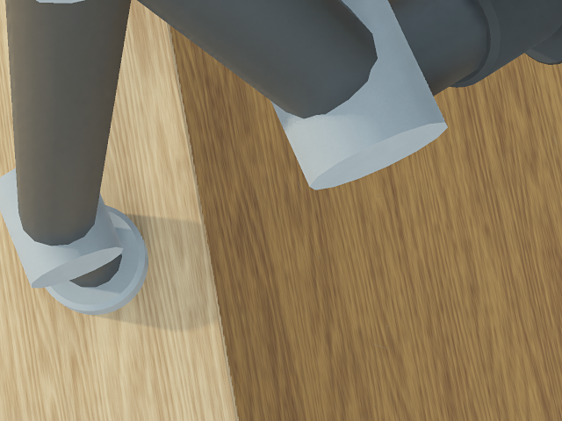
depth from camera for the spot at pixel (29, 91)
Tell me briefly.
54.8 cm or so.
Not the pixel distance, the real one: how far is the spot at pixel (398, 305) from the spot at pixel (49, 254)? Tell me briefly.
~95.3 cm
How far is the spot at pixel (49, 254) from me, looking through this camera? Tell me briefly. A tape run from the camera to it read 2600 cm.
2600 cm can't be right. It looks like about 79.5 cm.
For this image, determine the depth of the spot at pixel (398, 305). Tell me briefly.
I'd estimate 169.9 cm.
